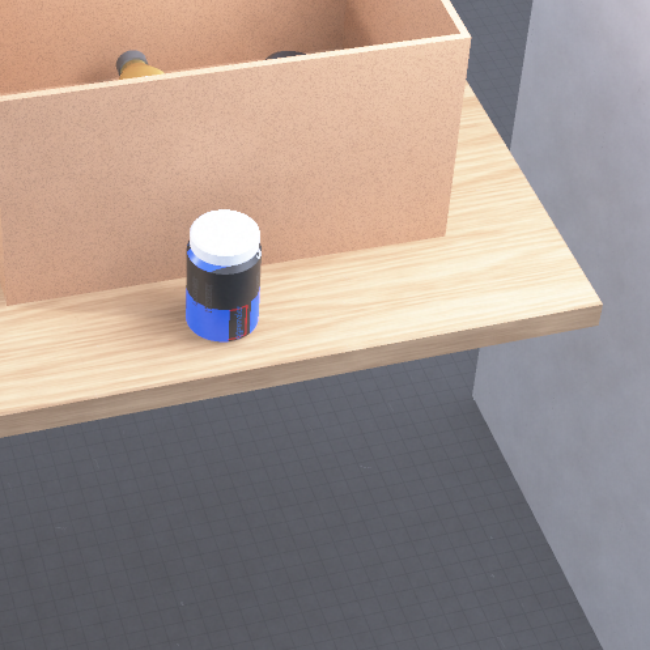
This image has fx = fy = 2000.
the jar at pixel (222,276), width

~0.06 metres

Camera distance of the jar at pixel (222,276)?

~1.64 metres

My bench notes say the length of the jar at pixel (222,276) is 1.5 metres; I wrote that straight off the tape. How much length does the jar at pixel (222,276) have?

1.5 metres can't be right. It looks like about 0.11 metres.

